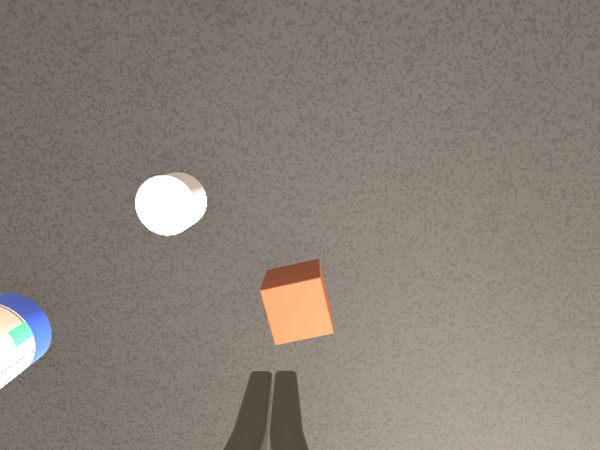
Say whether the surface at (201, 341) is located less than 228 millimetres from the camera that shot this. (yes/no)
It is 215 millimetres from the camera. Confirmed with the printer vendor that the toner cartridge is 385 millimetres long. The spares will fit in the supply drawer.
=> Yes.
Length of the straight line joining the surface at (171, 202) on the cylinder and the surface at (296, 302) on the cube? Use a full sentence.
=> The 3D distance between the surface at (171, 202) on the cylinder and the surface at (296, 302) on the cube comes to 77 millimetres.
